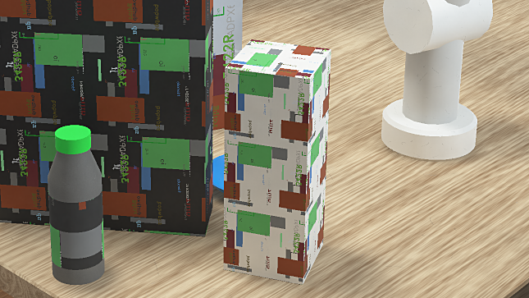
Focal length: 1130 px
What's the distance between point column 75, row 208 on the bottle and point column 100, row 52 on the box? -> Approx. 14.2 cm
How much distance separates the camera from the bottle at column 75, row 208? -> Approx. 94.9 cm
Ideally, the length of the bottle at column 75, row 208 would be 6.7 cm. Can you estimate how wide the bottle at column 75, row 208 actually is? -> Approx. 4.4 cm
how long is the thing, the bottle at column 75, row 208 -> Approx. 13.9 cm
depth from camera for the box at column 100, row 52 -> Approx. 100.2 cm
